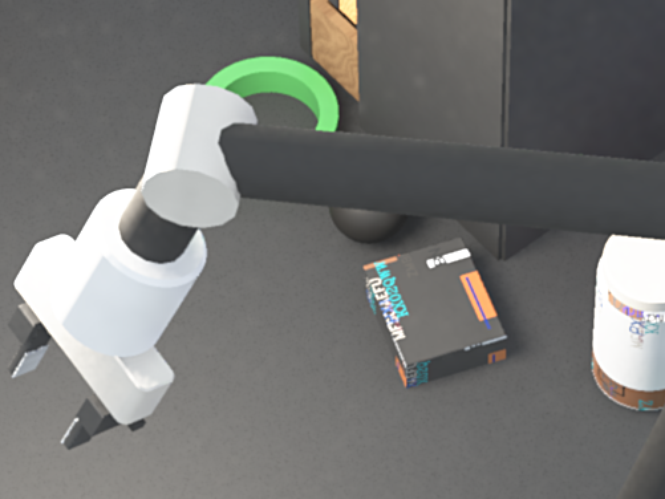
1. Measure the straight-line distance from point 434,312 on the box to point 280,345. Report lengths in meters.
0.11
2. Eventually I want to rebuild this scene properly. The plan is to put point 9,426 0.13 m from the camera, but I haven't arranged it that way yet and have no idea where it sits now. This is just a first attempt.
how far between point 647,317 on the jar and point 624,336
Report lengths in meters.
0.03
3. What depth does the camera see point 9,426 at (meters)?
2.46
